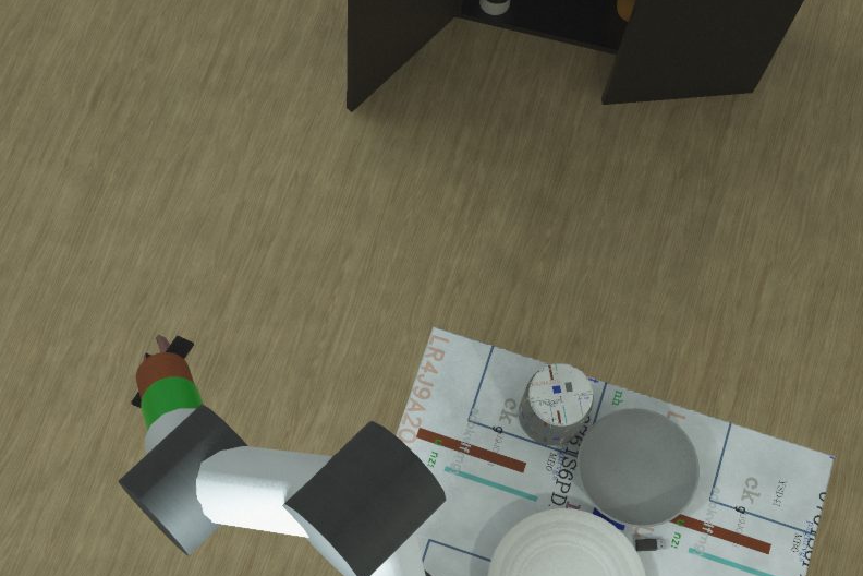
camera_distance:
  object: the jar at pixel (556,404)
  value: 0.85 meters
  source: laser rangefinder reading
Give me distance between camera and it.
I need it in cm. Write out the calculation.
Depth ≈ 85.0 cm (your figure)
There's nothing to calculate: the depth is 85.0 cm.
